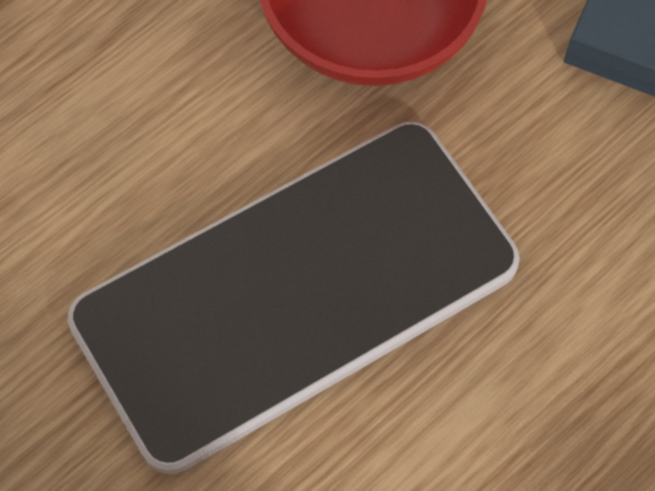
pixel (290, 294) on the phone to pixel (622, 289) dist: 11.7 cm
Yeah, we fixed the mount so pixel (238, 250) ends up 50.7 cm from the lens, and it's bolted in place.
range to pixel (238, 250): 50.7 cm
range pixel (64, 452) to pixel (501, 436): 14.7 cm
